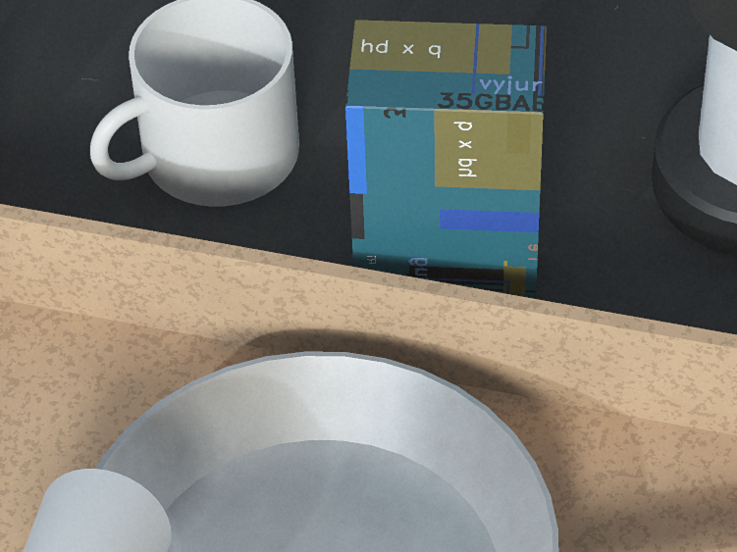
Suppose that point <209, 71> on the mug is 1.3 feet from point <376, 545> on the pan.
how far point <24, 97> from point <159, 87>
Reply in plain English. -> 0.3 feet
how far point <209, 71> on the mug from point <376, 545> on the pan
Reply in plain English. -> The stated value is 1.3 feet.
